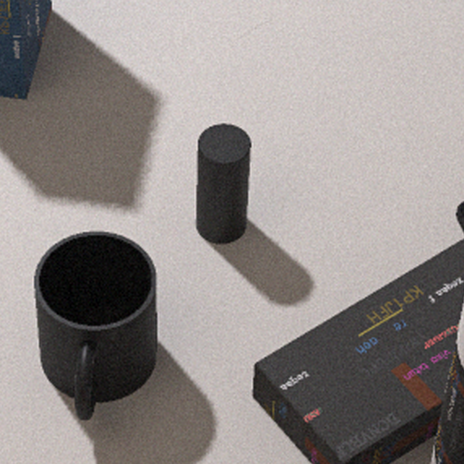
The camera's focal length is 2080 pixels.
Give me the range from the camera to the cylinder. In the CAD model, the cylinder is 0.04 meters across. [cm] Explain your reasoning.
Real size ≈ 4.0 cm (given)
Edges: (197, 182), (248, 185)
Size in the image = √((248 − 197)² + (185 − 182)²) = 51 px
Depth = focal length × real size / size in the image = 2080 × 4.0 / 51 = 163.1 cm
